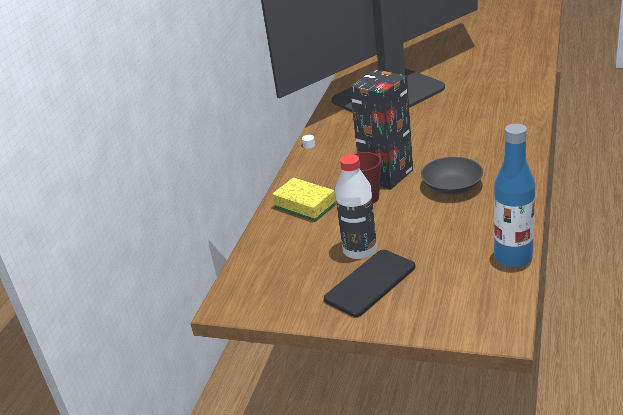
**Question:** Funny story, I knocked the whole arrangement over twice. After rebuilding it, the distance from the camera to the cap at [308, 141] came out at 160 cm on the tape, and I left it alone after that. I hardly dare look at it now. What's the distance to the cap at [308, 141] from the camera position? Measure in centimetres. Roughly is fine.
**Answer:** 160 cm

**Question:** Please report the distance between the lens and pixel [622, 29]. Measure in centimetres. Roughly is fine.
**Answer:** 305 cm

